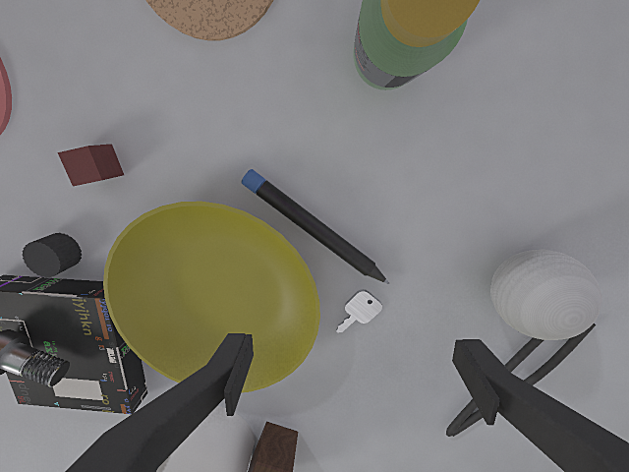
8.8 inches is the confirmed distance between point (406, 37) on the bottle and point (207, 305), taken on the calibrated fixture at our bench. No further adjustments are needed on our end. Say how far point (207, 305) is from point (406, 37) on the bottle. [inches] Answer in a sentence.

You said it's 8.8 inches.

